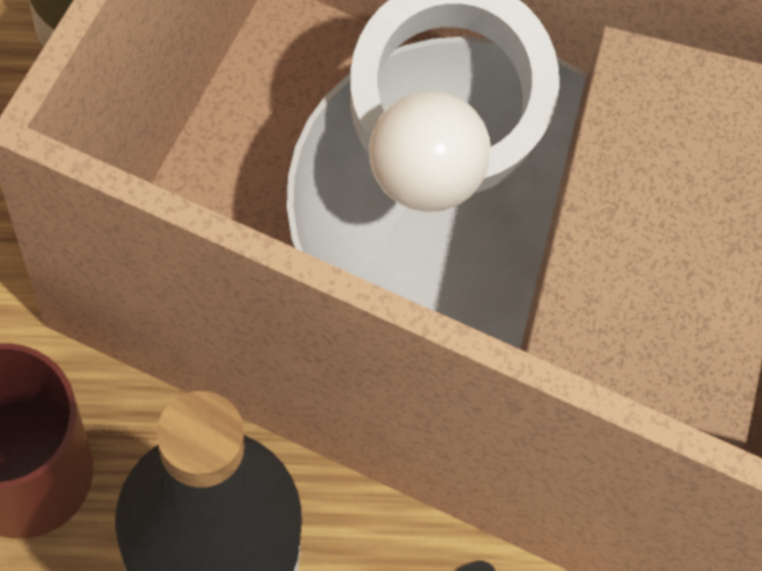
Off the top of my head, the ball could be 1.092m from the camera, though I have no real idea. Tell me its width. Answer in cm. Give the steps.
Distance from the camera ~ 81.0 cm
Edge pixels: (376, 124), (482, 178)
Size in pixels = sqrt((482 - 376)**2 + (178 - 124)**2) = 119 px
Focal length ~ 1760 px
Real size = distance from the camera * size in pixels / focal length = 81.0 * 119 / 1760 = 5.5 cm
